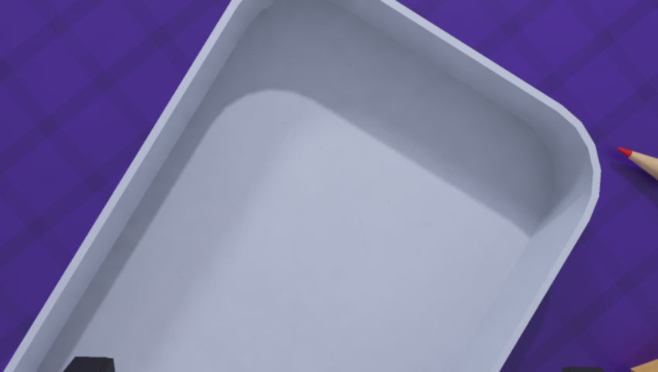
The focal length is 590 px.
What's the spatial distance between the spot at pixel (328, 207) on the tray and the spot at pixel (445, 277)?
approximately 0.06 m
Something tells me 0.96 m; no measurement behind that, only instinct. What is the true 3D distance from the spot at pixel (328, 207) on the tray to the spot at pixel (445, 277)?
approximately 0.06 m
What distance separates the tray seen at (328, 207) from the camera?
approximately 0.254 m
